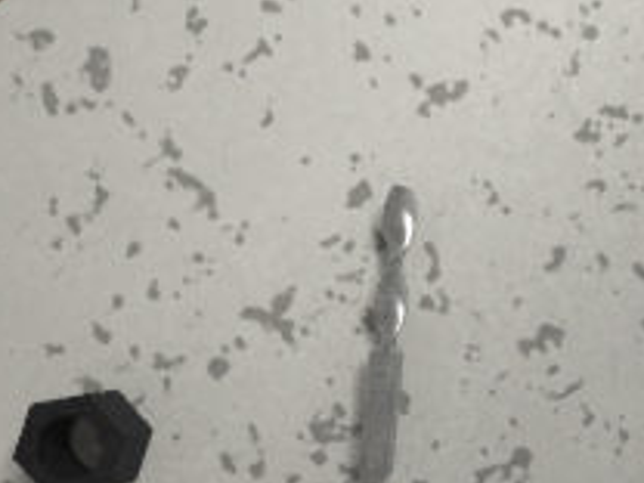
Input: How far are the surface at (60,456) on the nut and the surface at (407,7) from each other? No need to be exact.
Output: 19 cm
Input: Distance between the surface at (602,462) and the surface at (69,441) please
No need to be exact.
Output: 18 cm
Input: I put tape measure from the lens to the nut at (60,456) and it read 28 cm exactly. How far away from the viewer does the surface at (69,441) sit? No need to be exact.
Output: 29 cm
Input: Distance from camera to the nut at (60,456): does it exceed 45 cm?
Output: no
